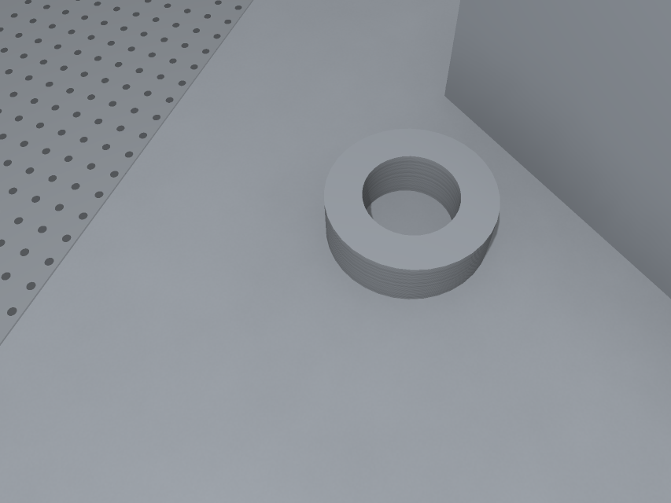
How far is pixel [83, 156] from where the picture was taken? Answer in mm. 1253
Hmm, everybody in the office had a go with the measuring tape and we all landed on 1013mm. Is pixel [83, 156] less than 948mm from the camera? No
